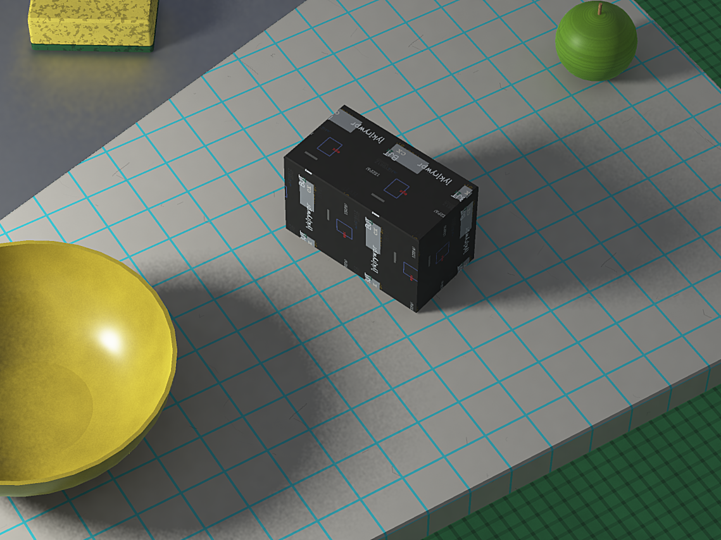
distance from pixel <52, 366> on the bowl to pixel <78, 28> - 0.3 m.
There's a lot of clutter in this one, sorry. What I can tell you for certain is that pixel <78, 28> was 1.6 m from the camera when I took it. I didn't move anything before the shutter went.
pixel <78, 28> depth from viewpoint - 1.6 m.
